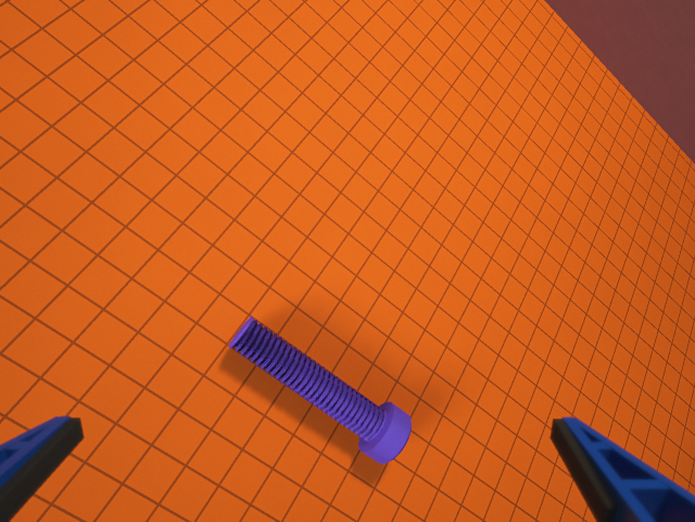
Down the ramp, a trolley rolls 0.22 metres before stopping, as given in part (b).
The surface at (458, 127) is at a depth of 0.359 metres.
